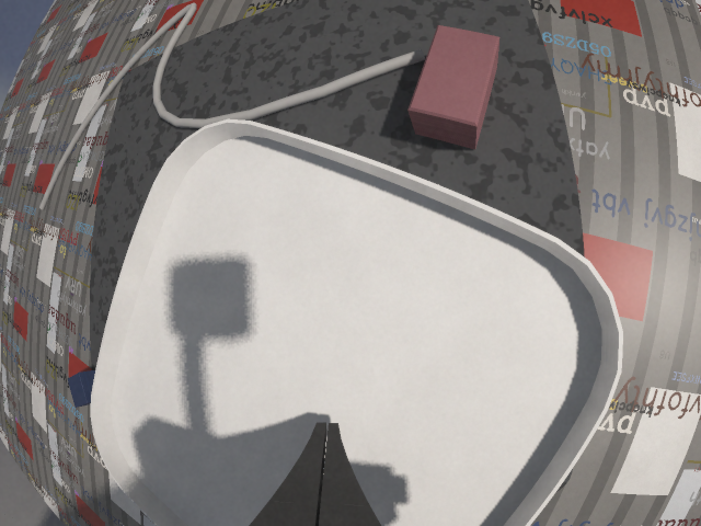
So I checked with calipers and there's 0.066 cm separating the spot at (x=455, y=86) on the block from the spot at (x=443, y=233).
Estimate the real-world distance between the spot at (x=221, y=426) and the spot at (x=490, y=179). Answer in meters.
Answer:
approx 0.193 m
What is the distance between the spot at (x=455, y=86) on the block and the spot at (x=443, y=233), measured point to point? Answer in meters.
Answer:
0.066 cm can't be right. It looks like about 0.066 m.
